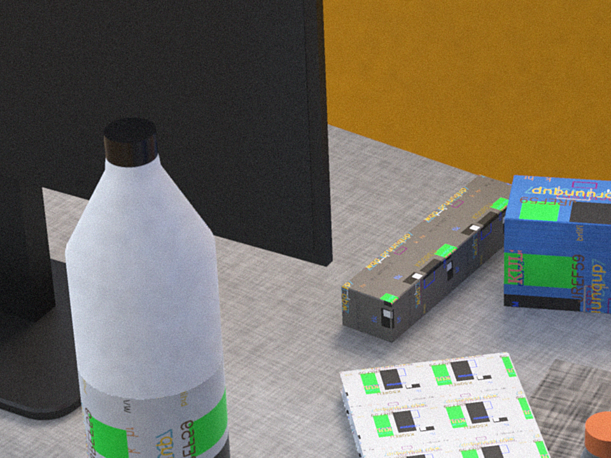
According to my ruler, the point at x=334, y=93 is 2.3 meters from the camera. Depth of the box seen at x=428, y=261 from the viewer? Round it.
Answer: 1.7 meters
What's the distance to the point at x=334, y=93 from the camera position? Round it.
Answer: 2.3 meters
